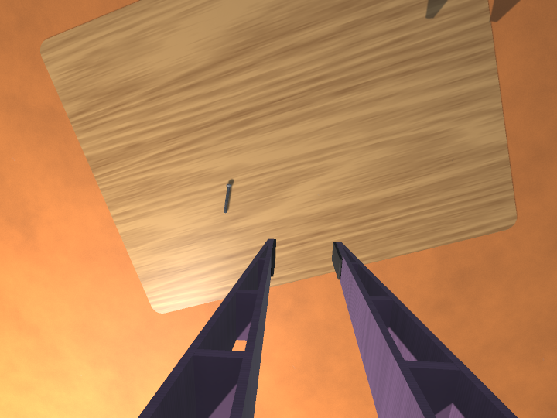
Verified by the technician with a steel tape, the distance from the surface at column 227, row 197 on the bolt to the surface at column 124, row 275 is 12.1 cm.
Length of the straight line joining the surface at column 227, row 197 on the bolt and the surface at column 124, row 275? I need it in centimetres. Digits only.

12.1

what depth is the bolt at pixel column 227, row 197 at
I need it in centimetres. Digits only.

23

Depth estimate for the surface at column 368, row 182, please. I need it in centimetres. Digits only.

22.2

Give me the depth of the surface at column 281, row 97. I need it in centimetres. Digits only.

21.3

